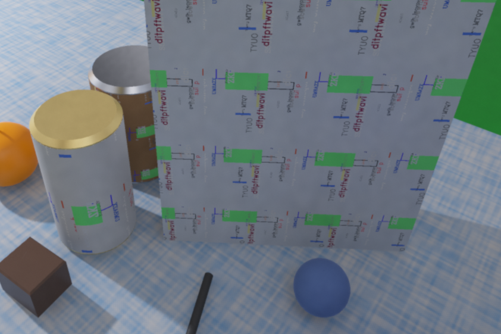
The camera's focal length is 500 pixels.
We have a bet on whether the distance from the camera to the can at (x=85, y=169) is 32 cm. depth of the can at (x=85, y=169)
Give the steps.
Actual size: about 6.3 cm
Endpoints: (44, 183), (128, 160)
Size in the image = sqrt((128 - 44)^2 + (183 - 160)^2) = 87 px
Distance = focal length * actual size / size in the image = 500 * 6.3 / 87 = 36.2 cm
